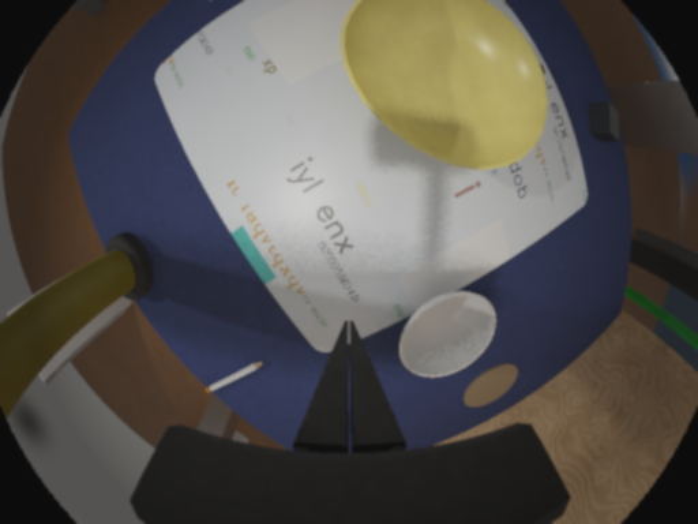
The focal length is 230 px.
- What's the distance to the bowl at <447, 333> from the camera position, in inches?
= 9.8
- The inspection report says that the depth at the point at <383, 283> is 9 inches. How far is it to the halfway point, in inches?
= 4.5
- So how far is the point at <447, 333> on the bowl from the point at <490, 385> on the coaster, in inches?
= 6.6
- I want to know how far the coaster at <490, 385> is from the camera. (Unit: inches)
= 11.6
